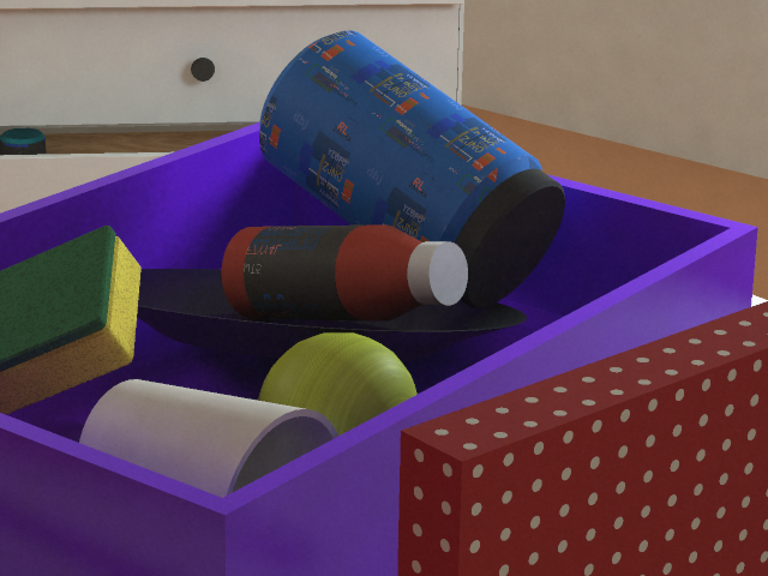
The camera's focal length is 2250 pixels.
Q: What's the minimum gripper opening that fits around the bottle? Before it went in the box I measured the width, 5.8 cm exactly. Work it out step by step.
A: True span ≈ 5.8 cm (your figure)
So the width is 5.8 cm.
